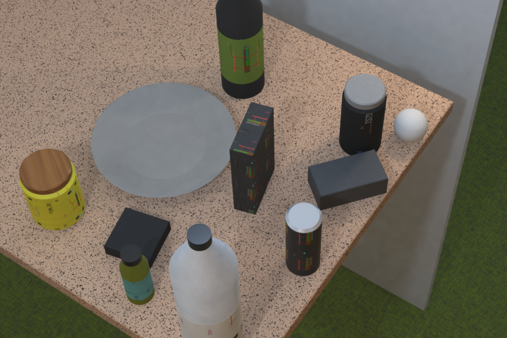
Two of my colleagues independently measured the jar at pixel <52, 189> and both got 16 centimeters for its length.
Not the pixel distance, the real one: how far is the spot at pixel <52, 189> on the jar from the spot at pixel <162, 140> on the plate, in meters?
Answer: 0.3
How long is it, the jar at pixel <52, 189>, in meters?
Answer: 0.16
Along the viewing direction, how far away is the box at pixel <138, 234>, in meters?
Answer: 1.84
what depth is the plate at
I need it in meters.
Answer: 2
